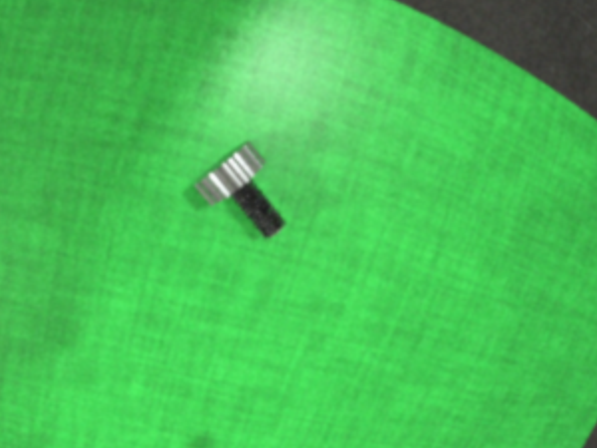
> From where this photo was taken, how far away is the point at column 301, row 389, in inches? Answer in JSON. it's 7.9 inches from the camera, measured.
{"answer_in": 7.9}
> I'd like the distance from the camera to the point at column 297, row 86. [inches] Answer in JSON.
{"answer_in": 7}
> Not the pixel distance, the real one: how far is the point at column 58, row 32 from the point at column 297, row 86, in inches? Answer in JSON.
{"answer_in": 3.5}
